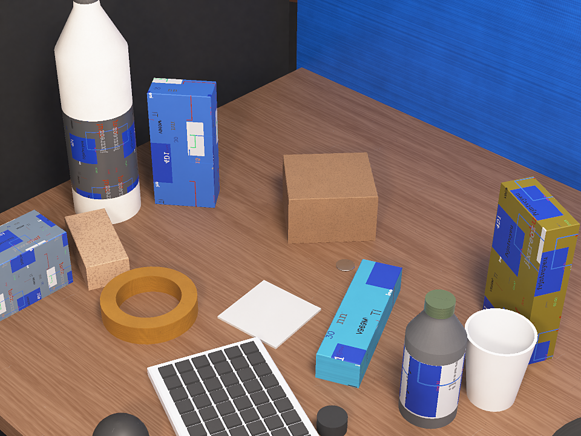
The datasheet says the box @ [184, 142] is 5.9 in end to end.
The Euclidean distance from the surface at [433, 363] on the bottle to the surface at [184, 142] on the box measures 16.5 in.
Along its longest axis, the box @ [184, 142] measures 5.9 in.
